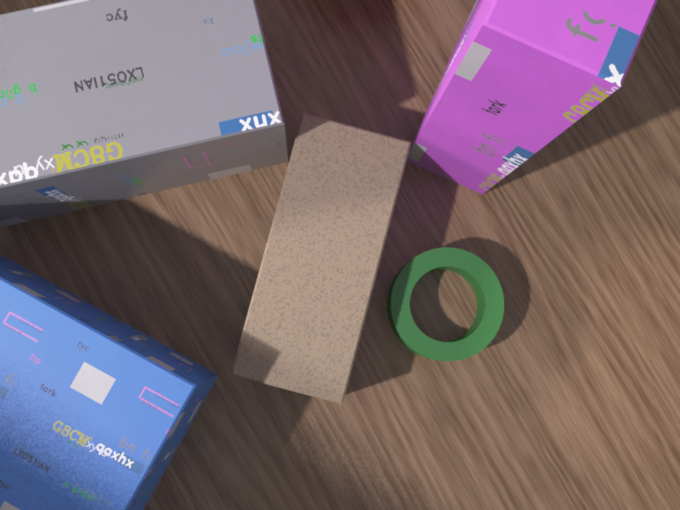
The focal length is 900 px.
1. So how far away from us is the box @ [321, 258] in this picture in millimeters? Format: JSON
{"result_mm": 357}
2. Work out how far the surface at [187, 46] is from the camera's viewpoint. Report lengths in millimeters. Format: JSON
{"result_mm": 328}
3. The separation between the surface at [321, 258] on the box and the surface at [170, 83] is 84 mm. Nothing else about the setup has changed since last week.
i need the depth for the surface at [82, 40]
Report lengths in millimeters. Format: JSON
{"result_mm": 310}
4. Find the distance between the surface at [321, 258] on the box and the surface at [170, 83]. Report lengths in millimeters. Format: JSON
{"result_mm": 84}
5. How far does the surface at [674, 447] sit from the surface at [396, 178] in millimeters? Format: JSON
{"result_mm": 164}
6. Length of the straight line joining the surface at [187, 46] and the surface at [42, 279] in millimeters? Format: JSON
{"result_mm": 120}
